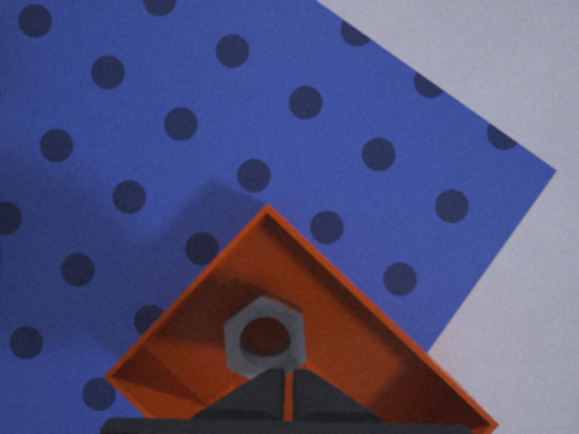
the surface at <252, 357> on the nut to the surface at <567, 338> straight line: 143 mm.
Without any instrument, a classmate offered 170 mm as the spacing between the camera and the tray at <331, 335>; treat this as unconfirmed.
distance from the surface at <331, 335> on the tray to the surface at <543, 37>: 166 mm.
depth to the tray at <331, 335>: 175 mm.
